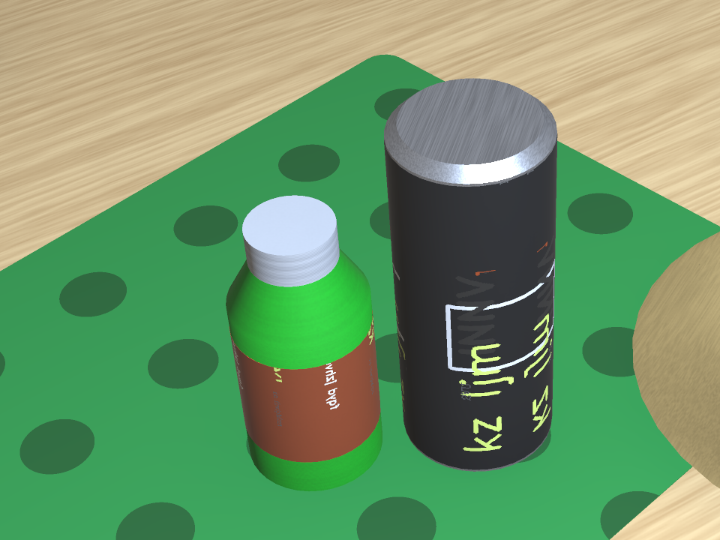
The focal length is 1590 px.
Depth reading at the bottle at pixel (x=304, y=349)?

0.507 meters

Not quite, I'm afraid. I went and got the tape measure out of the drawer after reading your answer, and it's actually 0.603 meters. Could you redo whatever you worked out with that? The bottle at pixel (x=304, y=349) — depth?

0.603 meters

